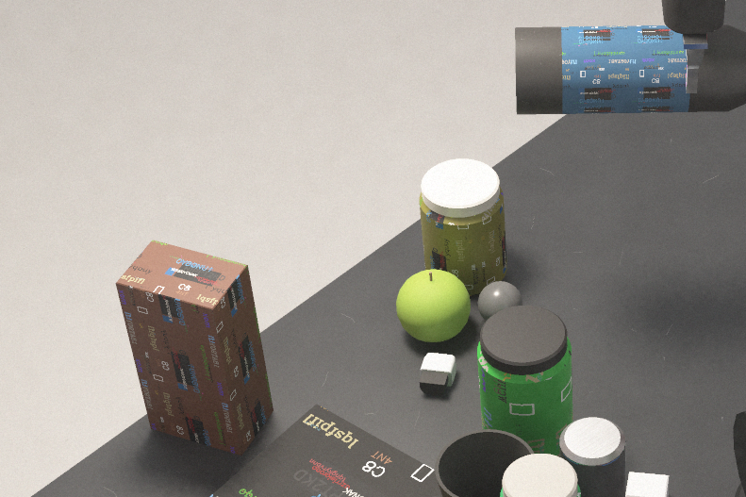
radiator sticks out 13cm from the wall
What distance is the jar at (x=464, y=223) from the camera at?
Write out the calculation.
Physical size ≈ 7.8 cm
Edges: (422, 229), (503, 224)
Size in the image = √((503 - 422)² + (229 - 224)²) = 81 px
Focal length ≈ 1890 px
Depth = focal length × physical size / size in the image = 1890 × 7.8 / 81 = 182.0 cm
